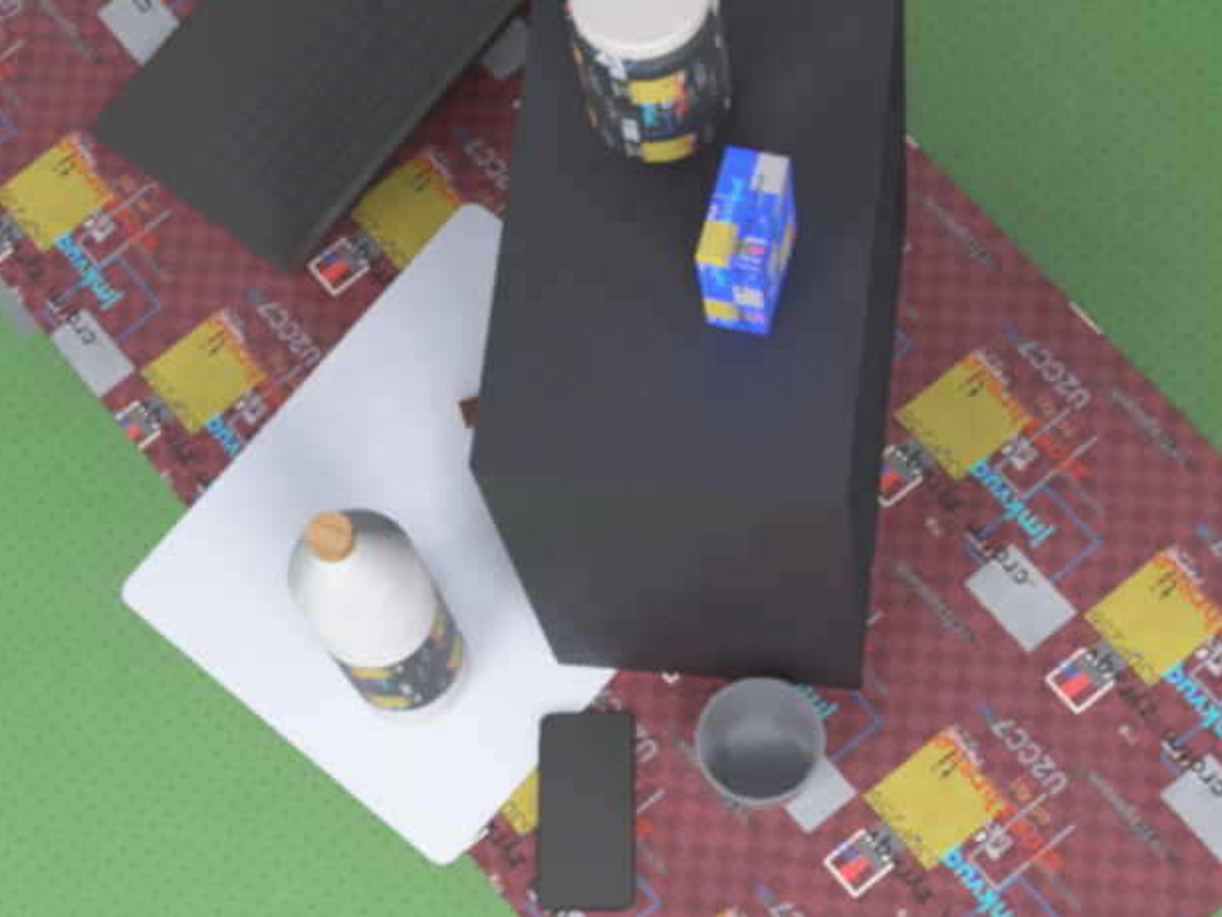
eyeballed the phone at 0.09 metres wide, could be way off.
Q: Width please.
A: 0.07 metres
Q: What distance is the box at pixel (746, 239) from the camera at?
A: 1.59 metres
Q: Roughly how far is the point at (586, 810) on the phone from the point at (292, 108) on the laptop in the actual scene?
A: 0.62 metres
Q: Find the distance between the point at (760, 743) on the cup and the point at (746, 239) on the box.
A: 0.53 metres
